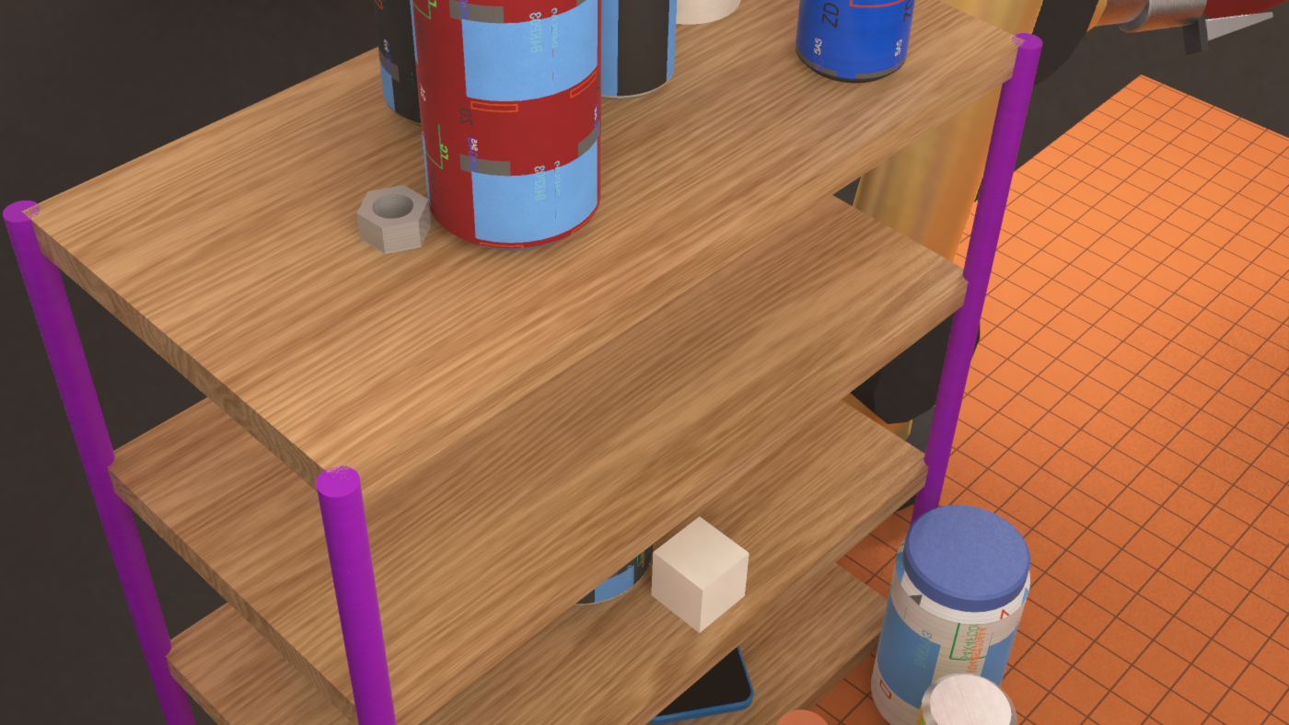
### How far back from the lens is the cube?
Approx. 845 mm

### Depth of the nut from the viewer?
Approx. 625 mm

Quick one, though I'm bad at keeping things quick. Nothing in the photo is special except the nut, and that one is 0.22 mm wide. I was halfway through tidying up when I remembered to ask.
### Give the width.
I think there's been a mix-up: it looks like 29 mm, not 0.22 mm.

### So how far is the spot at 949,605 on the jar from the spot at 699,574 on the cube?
Approx. 167 mm

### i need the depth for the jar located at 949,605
Approx. 915 mm

